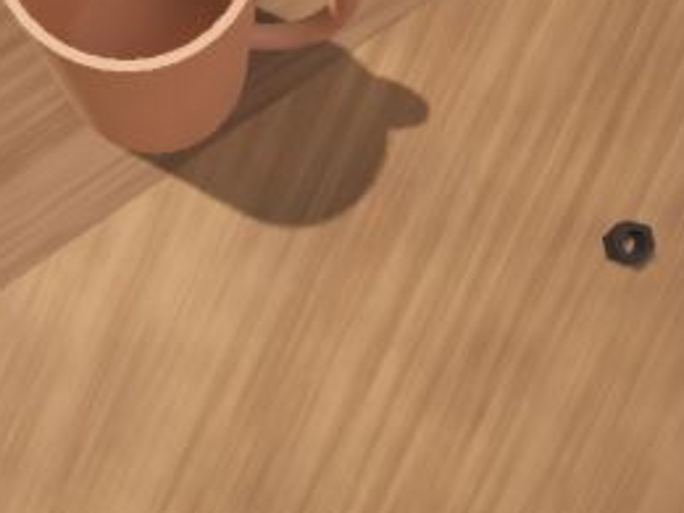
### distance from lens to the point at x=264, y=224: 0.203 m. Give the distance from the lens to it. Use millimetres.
The point at x=264, y=224 is at a depth of 203 millimetres.

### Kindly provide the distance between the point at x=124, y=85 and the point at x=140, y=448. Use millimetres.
In the real scene, the point at x=124, y=85 and the point at x=140, y=448 are separated by 109 millimetres, point to point.

